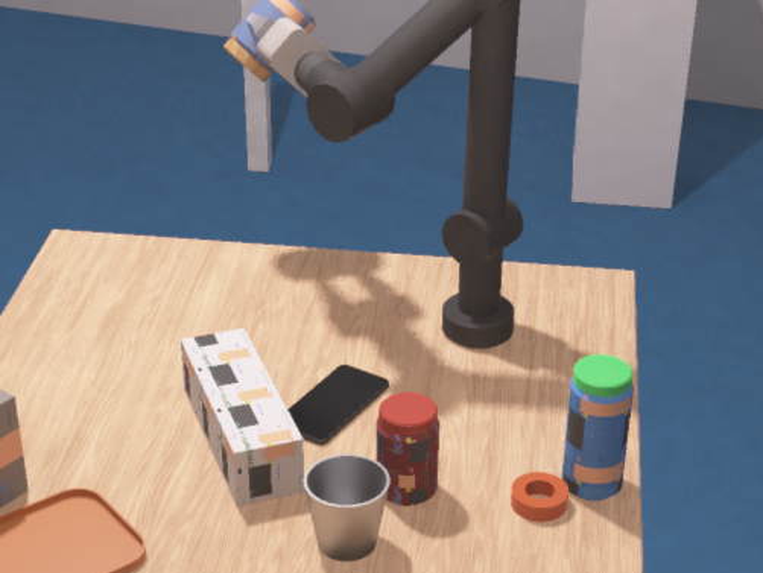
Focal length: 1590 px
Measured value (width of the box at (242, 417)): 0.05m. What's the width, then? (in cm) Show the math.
Real size = 5.0 cm (given)
So the width is 5.0 cm.
